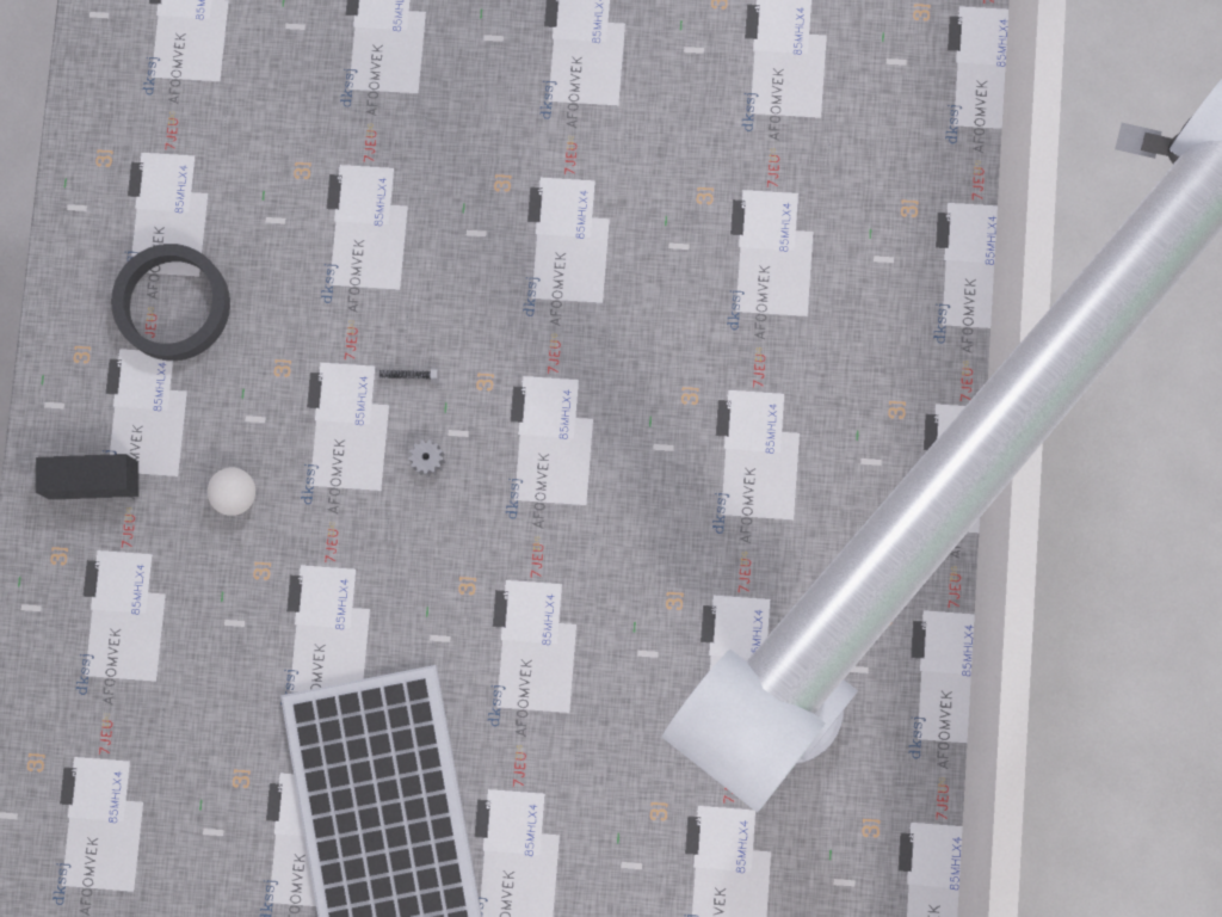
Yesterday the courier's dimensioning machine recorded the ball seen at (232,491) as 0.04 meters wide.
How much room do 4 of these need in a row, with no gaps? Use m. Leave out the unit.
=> 0.16
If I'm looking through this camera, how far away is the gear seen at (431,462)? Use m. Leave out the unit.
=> 2.21
